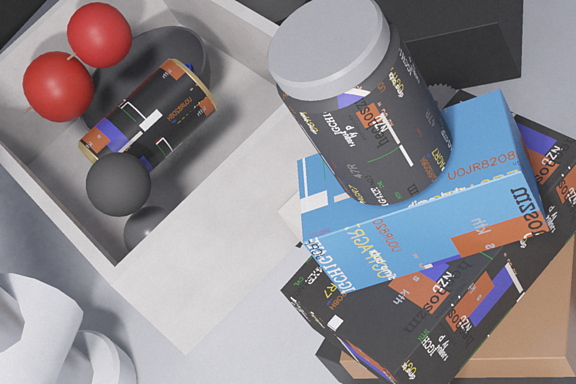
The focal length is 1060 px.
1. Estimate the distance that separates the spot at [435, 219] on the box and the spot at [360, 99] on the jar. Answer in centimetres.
11 centimetres
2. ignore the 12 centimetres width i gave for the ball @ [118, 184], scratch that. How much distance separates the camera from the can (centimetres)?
96 centimetres
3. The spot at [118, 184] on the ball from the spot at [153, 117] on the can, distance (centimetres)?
9 centimetres
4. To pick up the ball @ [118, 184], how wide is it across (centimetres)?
6 centimetres
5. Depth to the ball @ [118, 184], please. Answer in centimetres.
90 centimetres
